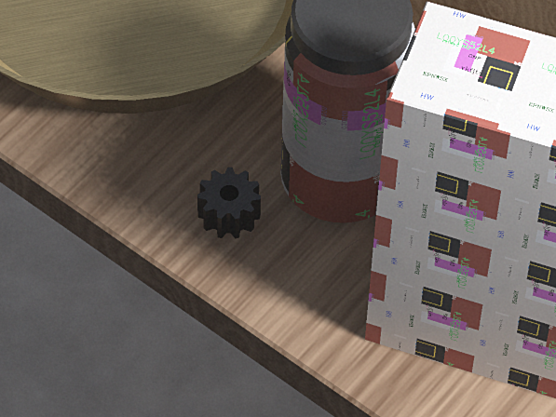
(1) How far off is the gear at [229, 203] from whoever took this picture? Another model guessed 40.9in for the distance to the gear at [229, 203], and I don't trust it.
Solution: About 52.4in from the camera.
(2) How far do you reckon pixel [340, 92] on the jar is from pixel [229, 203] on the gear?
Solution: ~4.6in
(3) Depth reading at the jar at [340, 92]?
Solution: Estimated at 49in.
